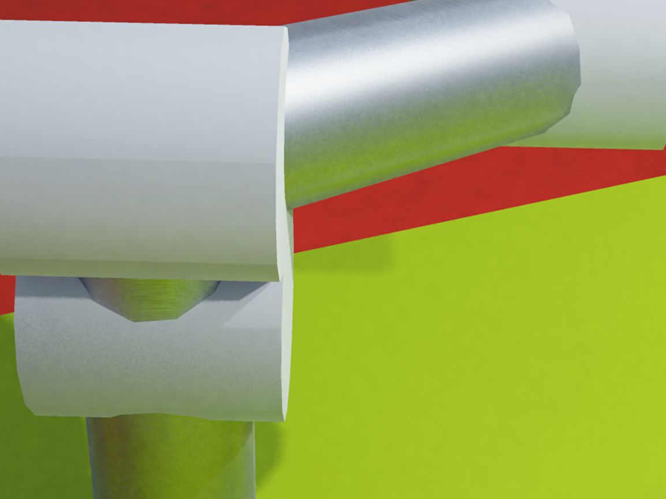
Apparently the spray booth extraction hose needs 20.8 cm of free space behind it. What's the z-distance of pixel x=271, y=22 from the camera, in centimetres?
302.7 cm
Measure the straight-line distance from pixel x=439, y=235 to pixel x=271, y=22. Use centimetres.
205.7 cm
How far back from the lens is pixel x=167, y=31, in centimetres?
52.6 cm
